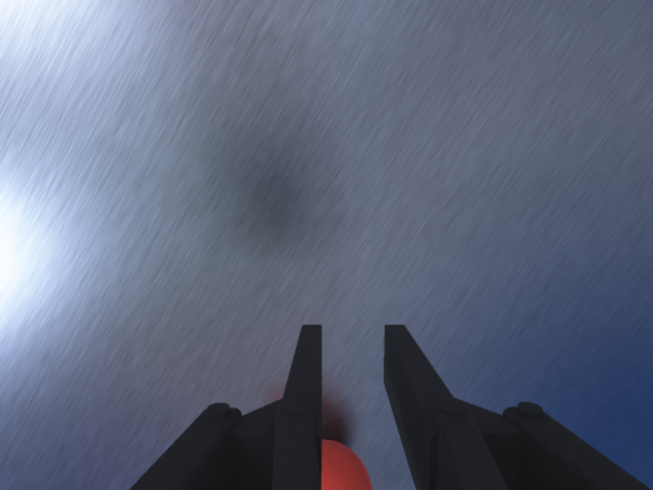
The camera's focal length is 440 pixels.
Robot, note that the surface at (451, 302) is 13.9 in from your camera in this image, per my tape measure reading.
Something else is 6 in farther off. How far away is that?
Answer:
19.9 in
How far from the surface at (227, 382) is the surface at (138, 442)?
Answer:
3.3 in
